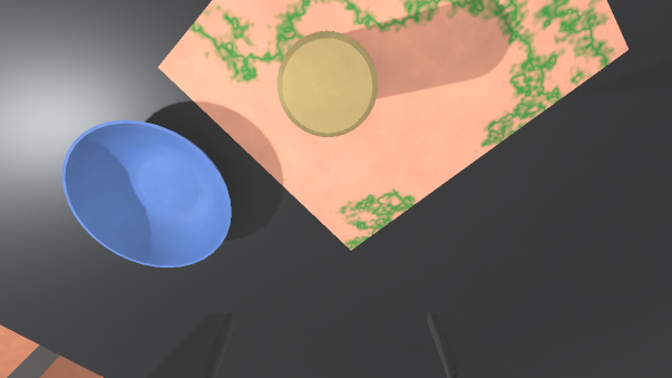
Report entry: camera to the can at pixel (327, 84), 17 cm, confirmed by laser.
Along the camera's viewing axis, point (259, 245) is 34.2 cm out.
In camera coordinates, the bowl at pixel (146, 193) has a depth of 31.1 cm.
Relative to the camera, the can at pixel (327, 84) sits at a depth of 17 cm.
